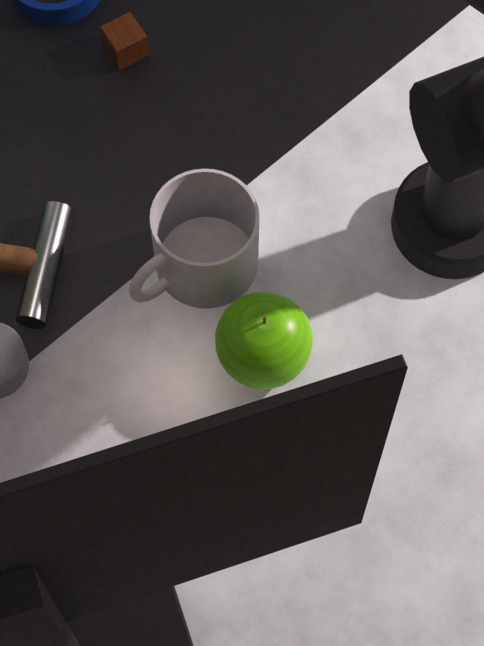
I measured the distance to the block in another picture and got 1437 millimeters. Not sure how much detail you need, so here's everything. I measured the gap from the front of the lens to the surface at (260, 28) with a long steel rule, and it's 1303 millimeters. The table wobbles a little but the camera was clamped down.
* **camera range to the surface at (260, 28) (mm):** 1303
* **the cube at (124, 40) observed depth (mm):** 1259
